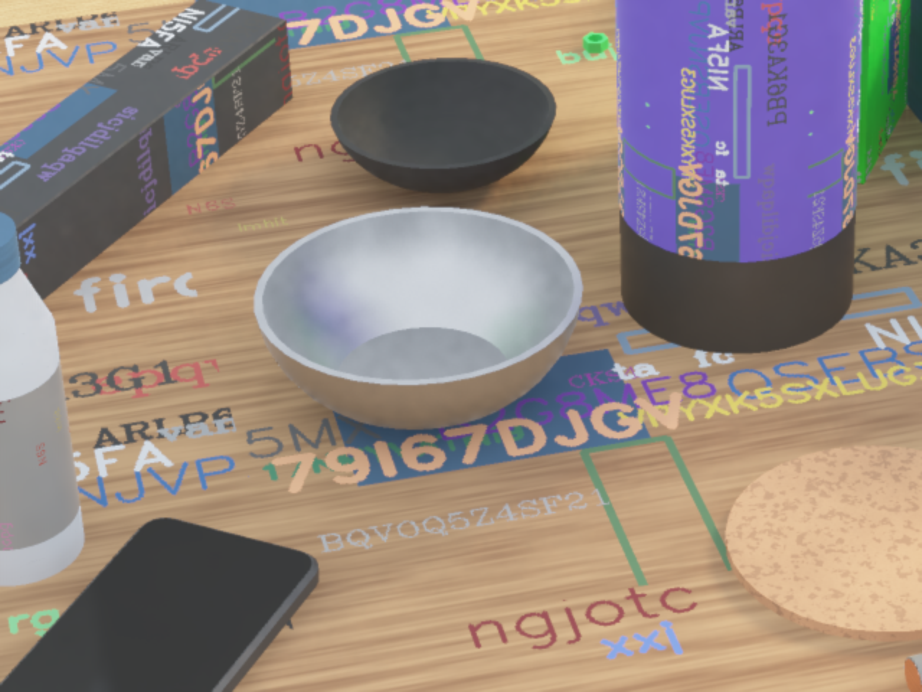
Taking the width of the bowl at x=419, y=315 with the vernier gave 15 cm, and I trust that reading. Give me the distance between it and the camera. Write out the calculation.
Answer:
Physical size ~ 15.0 cm (given)
Endpoints: (257, 318), (576, 318)
Size in pixels = 576 - 257 = 319 px
Focal length ~ 3070 px
Depth = focal length * physical size / size in pixels = 3070 * 15.0 / 319 = 144.4 cm
